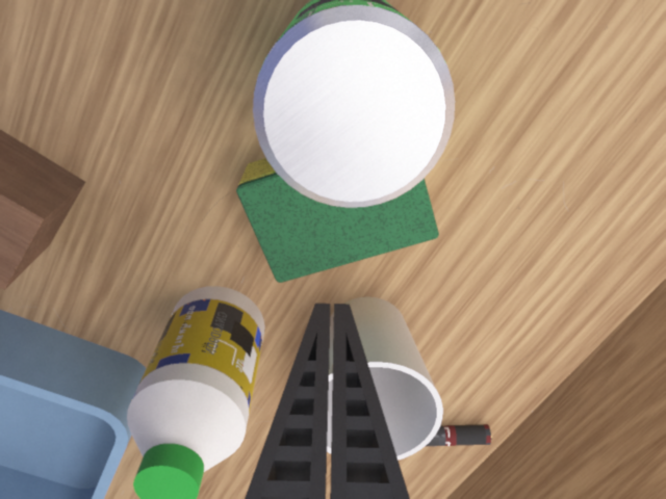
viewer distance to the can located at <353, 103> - 17.2 cm
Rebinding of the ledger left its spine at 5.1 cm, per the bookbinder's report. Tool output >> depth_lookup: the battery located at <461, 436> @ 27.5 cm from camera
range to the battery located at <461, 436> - 27.5 cm
